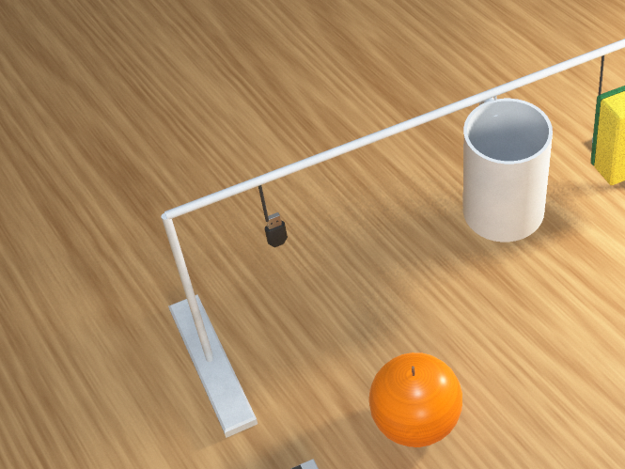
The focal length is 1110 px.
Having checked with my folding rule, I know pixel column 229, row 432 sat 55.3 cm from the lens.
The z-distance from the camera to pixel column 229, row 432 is 55.3 cm.
